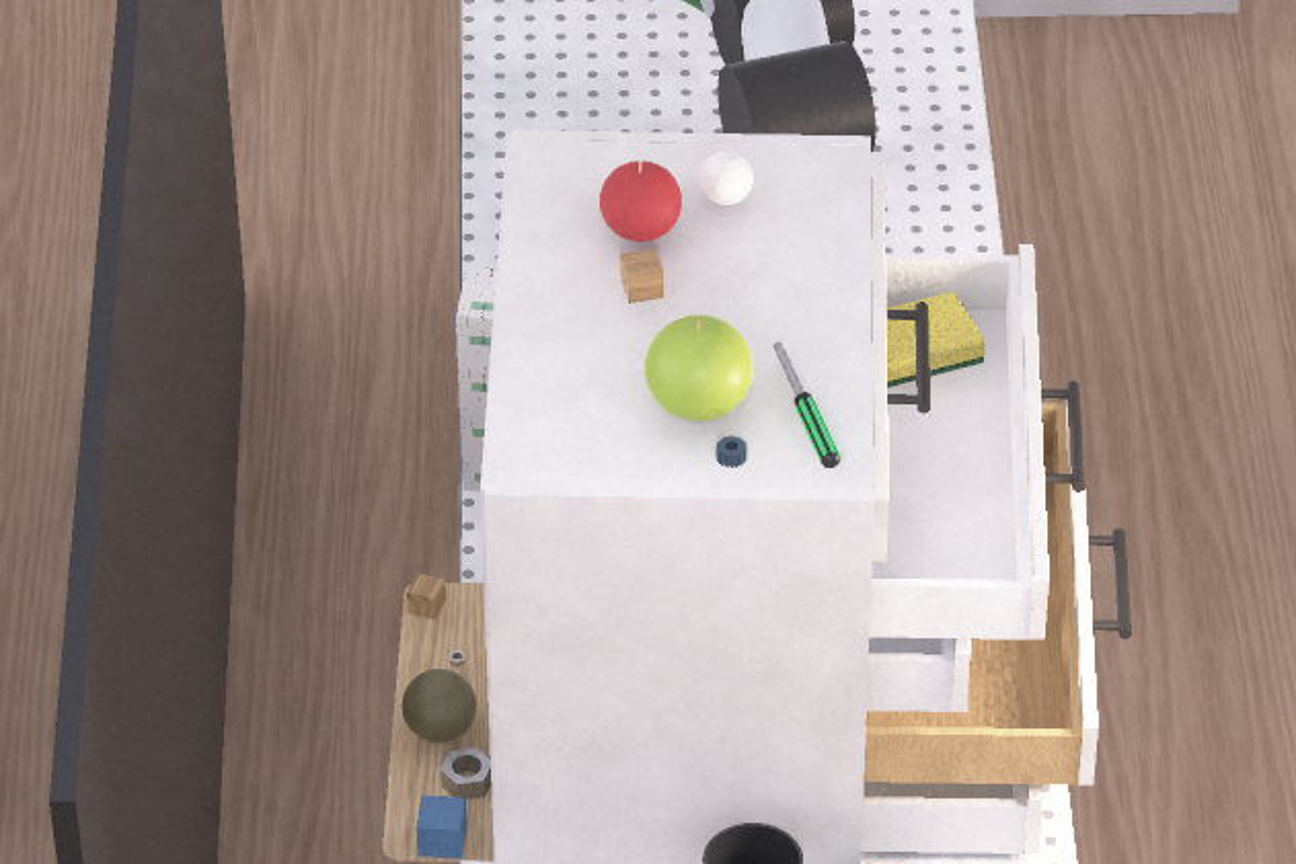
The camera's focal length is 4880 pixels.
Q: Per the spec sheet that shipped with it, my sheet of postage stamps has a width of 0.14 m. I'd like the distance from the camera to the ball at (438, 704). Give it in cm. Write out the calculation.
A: Real size ≈ 6.0 cm
Endpoints: (403, 705), (475, 705)
Apparent size = 475 - 403 = 72 px
Depth = focal length * real size / apparent size = 4880 * 6.0 / 72 = 406.7 cm
